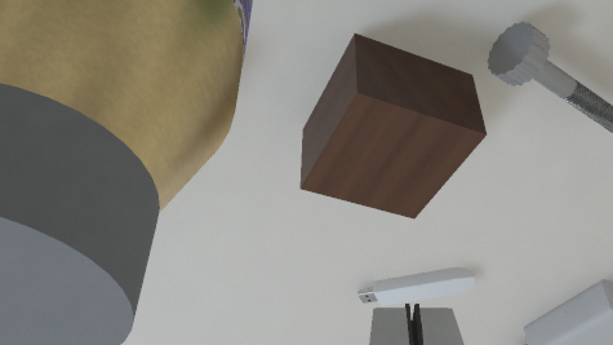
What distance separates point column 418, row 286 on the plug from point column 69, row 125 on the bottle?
~0.191 metres
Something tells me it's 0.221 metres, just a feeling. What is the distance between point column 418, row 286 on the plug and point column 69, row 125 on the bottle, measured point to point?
That's roughly 0.191 metres.
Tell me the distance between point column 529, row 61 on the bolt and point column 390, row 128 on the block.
The distance is about 0.036 metres.
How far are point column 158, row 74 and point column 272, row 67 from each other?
I'd say 0.098 metres.
